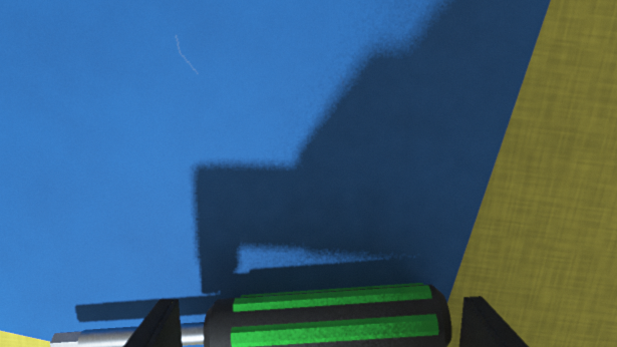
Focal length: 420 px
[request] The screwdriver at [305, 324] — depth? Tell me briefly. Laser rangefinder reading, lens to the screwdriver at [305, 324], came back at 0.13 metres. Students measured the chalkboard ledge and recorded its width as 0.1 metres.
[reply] Seen from the camera, the screwdriver at [305, 324] lies at a depth of 0.13 metres.
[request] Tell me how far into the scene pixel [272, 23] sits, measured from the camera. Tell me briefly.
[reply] Pixel [272, 23] is at a depth of 0.13 metres.
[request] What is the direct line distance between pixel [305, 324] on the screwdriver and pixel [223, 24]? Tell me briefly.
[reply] Taking depth into account, pixel [305, 324] on the screwdriver and pixel [223, 24] are 0.1 metres apart.
